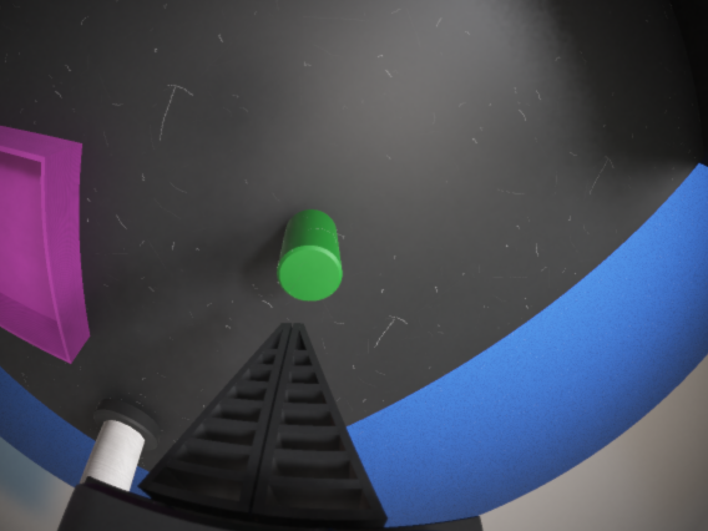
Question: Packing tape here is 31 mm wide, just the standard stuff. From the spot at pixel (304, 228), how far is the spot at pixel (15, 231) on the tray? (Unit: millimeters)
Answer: about 264 mm

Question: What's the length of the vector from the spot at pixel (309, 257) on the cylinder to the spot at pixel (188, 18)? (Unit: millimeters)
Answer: about 157 mm

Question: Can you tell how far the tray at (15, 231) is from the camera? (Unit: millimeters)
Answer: about 164 mm

